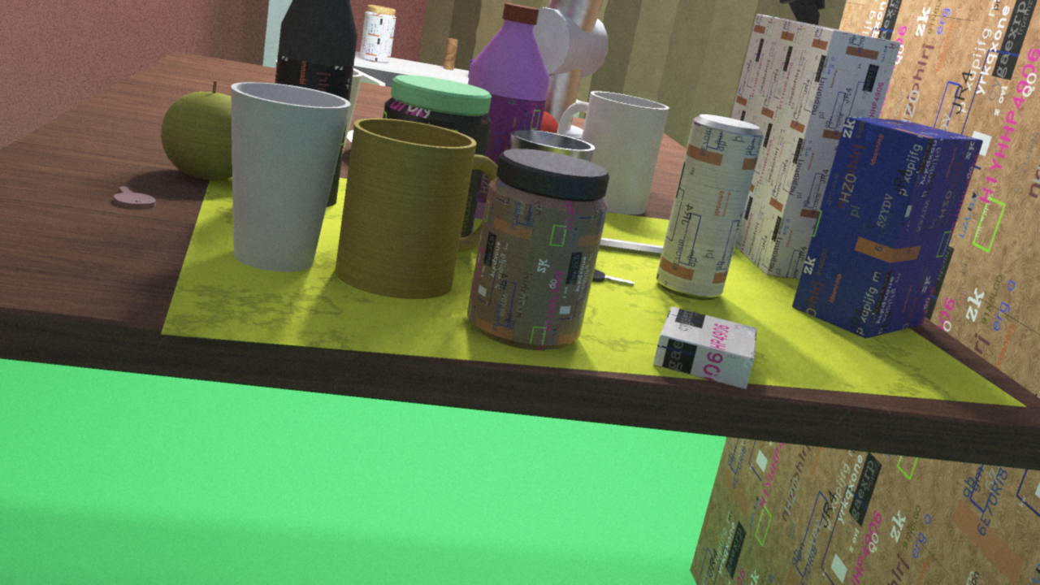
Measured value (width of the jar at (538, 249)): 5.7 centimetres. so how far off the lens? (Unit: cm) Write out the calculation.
True size = 5.7 cm (given)
Edges: (479, 238), (595, 262)
Apparent size = √((595 - 479)² + (262 - 238)²) = 118 px
Focal length ≈ 990 px
Depth = focal length · true size / apparent size = 990 · 5.7 / 118 = 47.8 cm
